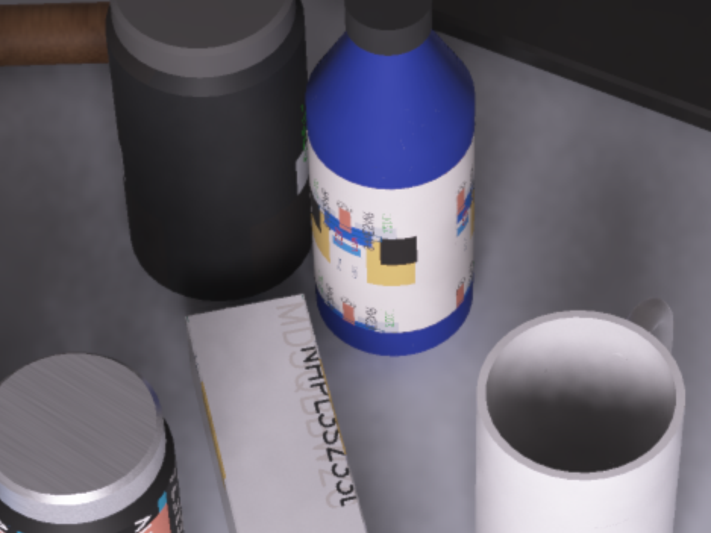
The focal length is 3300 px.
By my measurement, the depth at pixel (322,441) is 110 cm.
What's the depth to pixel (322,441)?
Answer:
110 cm
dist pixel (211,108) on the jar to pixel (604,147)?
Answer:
19.1 cm
